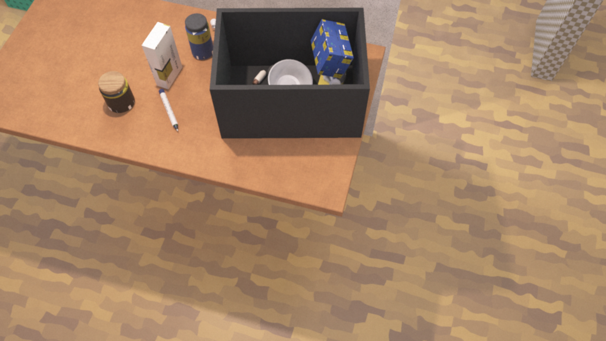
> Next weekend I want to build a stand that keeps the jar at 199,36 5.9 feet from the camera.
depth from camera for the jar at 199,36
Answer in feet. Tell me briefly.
Approximately 5.1 feet.
